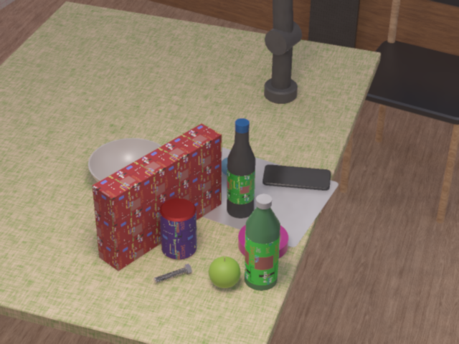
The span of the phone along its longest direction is 0.15 meters.
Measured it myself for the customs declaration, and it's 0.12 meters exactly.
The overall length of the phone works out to 0.12 meters.
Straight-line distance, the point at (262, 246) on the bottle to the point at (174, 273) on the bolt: 0.16 meters.
